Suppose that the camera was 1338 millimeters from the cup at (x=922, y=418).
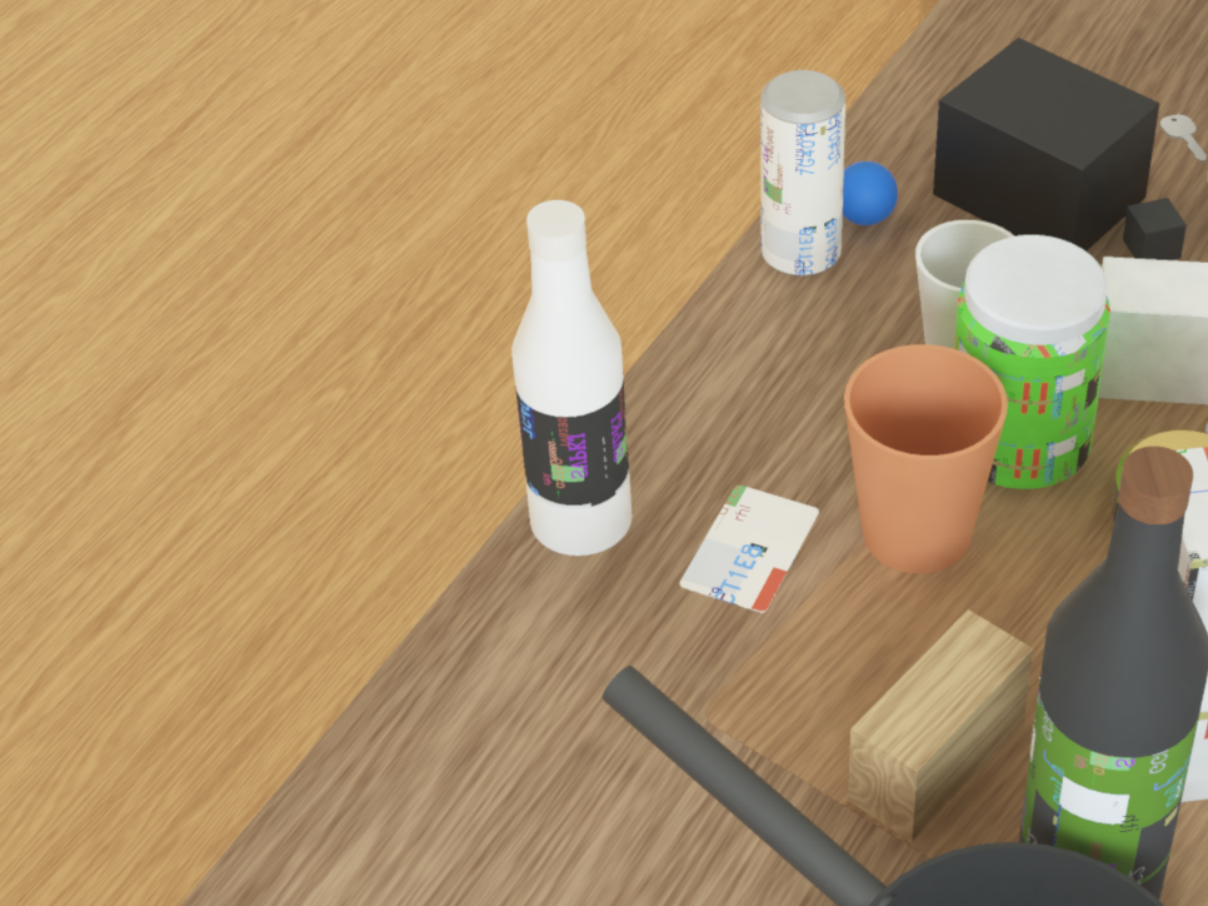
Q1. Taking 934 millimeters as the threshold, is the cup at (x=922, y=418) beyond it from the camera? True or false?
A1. true

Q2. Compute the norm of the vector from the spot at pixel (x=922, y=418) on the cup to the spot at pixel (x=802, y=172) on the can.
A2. Straight line: 201 millimeters.

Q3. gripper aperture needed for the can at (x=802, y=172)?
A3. 52 millimeters

